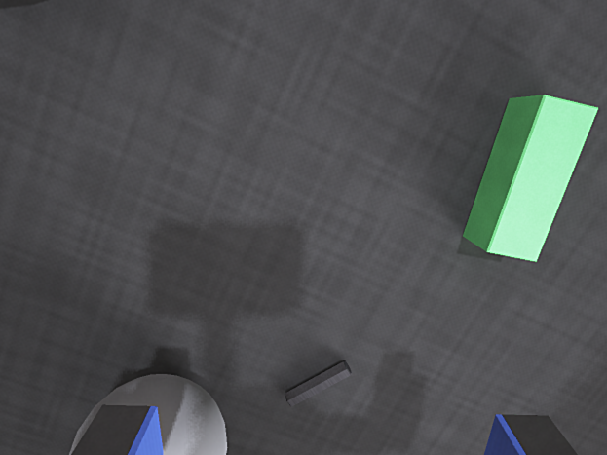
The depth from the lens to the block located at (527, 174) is 14.9 cm.
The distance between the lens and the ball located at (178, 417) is 15.4 cm.
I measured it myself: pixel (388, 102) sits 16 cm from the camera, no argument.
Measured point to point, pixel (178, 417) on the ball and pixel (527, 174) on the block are 17 cm apart.
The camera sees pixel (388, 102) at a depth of 16 cm.
